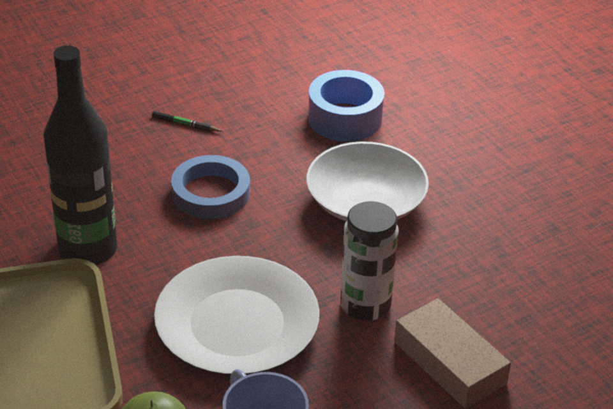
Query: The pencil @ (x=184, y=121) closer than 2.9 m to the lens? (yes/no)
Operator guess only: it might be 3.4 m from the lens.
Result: yes
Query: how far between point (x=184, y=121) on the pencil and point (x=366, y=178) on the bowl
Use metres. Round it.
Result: 0.3 m
